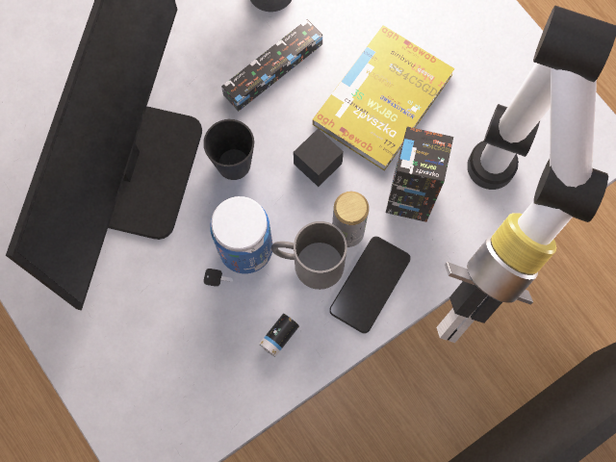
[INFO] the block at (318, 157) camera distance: 1.42 m
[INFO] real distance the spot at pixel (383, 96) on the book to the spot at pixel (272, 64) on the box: 0.19 m
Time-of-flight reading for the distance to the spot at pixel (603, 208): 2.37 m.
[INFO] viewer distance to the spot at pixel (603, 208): 2.37 m
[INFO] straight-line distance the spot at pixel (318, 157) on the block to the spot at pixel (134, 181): 0.31 m
